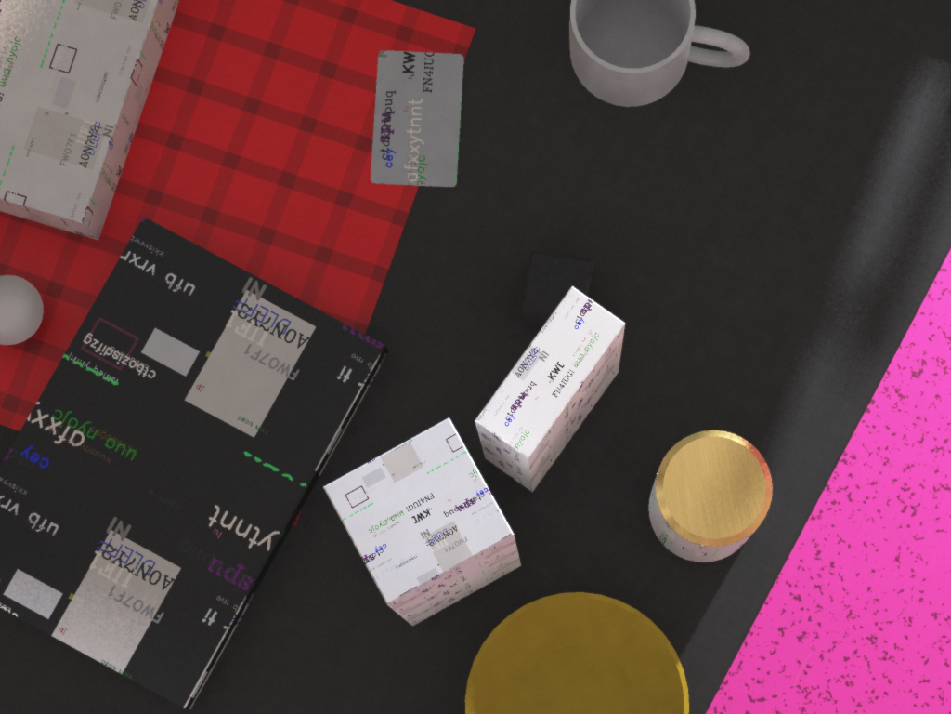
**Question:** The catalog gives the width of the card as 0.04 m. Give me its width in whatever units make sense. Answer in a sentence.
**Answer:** The card measures 0.04 m across.

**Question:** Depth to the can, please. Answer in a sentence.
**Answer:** The camera is separated from the can by 1.02 m.

